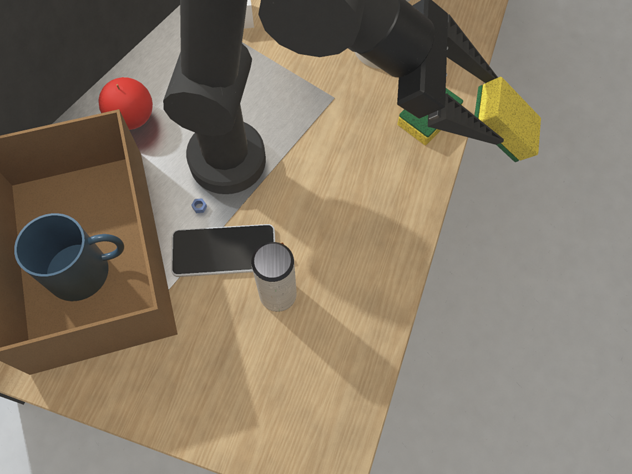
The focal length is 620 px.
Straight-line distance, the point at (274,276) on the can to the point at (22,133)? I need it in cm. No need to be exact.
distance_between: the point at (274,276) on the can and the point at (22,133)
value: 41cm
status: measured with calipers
41
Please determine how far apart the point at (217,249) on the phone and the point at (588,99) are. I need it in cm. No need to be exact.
168
